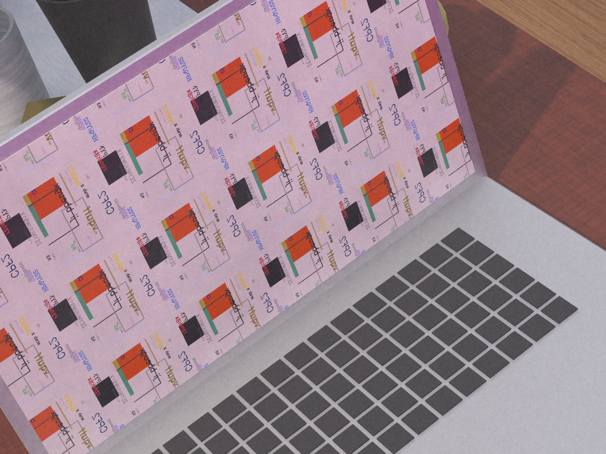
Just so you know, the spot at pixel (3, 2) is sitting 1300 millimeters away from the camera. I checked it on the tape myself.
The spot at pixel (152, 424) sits 879 millimeters from the camera.
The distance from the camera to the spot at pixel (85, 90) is 772 millimeters.
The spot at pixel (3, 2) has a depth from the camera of 1300 millimeters.
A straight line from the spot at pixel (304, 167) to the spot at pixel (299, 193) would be 17 millimeters long.
